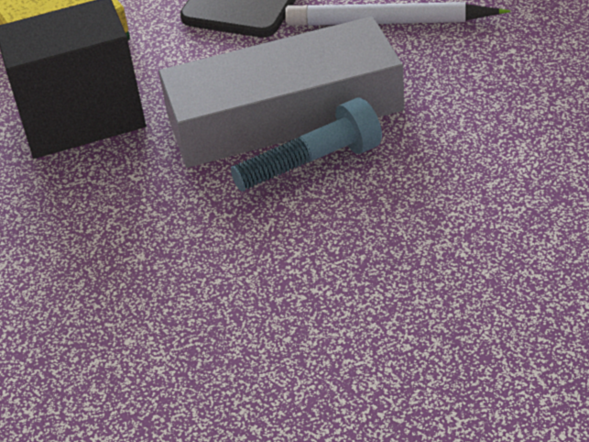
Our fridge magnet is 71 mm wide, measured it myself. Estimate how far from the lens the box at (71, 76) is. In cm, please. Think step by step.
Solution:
Physical size ≈ 7.0 cm
Opposite edges: (13, 93), (131, 59)
Size in pixels = √((131 - 13)² + (93 - 59)²) = 123 px
Focal length ≈ 1210 px
Depth = focal length · physical size / size in pixels = 1210 · 7.0 / 123 = 68.9 cm
